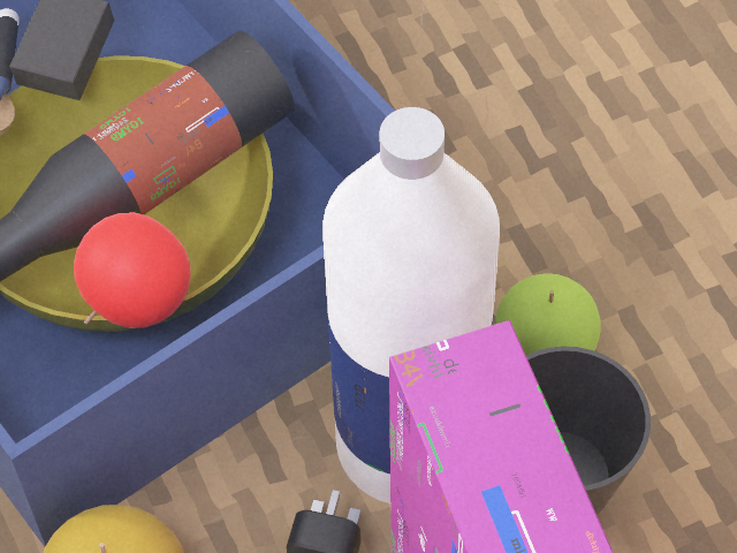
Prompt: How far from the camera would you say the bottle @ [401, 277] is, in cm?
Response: 91.2 cm, roughly.

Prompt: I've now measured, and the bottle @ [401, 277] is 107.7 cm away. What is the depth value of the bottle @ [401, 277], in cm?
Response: Depth: 107.7 cm.

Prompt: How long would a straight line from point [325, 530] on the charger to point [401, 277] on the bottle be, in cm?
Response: Straight line: 25.5 cm.

